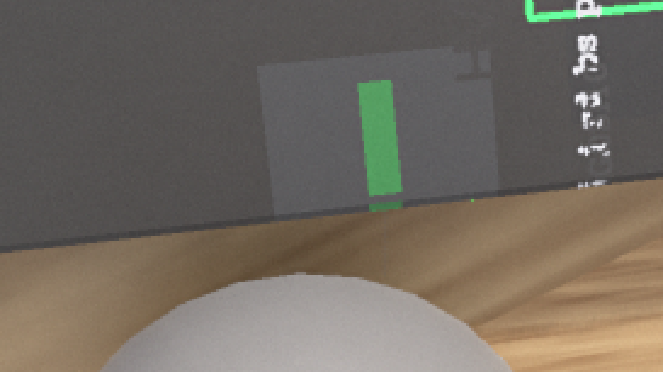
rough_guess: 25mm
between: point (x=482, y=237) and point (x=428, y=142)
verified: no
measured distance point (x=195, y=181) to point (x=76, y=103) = 15mm
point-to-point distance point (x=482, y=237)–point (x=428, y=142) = 32mm
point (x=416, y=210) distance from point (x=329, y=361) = 48mm
